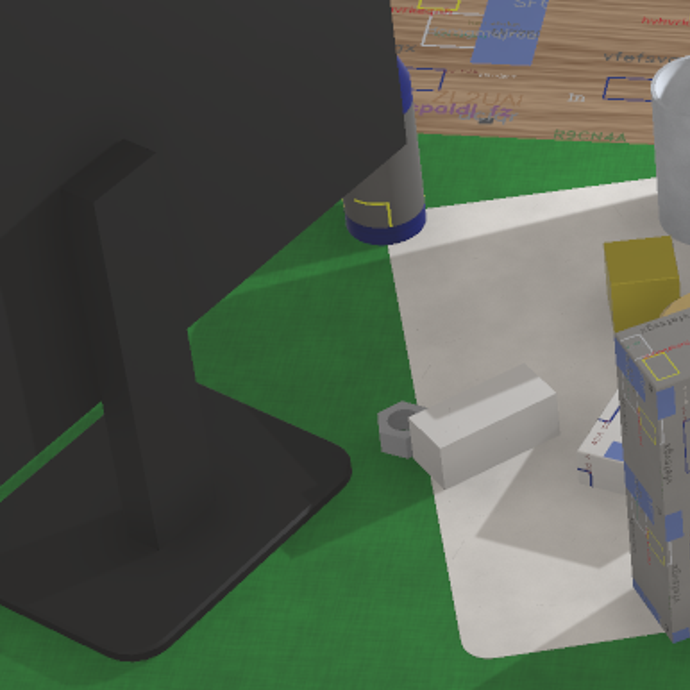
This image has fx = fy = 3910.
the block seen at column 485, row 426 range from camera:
8 feet.
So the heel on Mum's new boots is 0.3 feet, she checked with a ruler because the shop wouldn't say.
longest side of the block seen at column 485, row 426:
0.3 feet.
